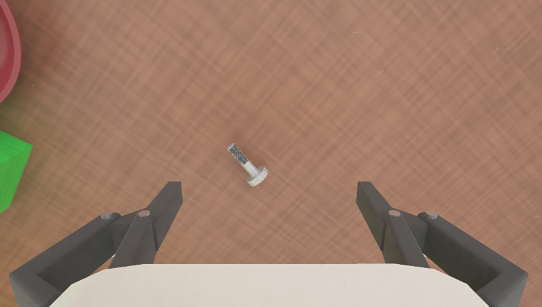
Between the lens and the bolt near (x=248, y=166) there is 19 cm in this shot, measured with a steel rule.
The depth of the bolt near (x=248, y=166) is 19 cm.
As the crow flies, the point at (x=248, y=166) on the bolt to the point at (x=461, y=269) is 11.4 cm.
